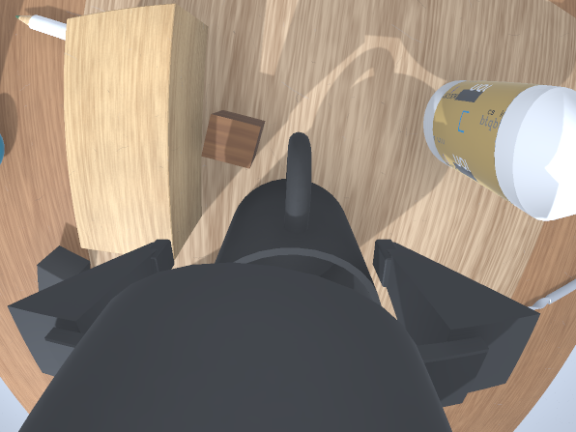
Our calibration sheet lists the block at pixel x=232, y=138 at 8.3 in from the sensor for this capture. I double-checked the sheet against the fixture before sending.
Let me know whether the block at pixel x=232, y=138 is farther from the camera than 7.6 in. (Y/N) Y
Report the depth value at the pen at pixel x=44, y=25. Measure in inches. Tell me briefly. In camera coordinates, the pen at pixel x=44, y=25 has a depth of 7.5 in.
